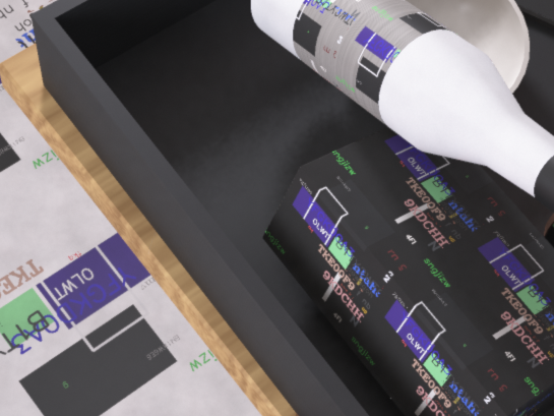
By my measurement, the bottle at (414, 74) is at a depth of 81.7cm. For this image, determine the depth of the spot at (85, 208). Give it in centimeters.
216.4
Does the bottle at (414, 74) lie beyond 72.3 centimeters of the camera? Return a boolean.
True
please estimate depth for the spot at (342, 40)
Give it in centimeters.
85.8
